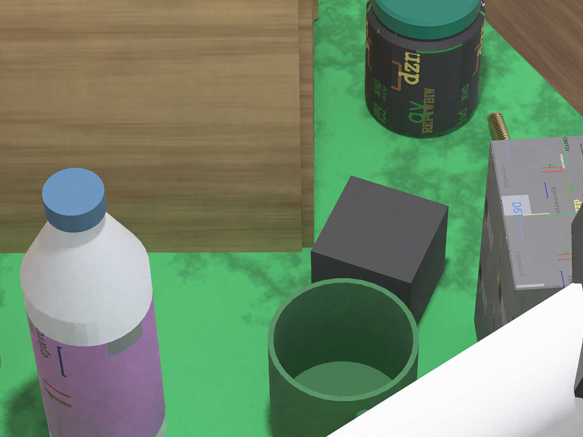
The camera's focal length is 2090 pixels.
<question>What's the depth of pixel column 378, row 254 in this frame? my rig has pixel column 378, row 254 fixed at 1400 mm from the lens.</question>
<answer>1400 mm</answer>
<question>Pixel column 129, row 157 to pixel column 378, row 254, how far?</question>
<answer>180 mm</answer>
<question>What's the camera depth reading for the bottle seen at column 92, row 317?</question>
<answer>1244 mm</answer>
